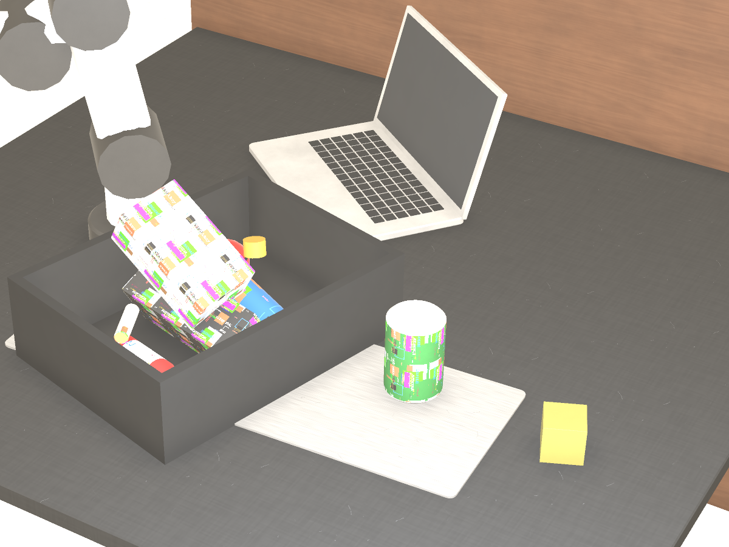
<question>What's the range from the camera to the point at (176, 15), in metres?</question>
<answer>4.53</answer>
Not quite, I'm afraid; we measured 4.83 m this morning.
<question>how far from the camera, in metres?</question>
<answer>4.83</answer>
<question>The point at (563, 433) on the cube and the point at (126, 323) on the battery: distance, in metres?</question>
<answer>0.6</answer>
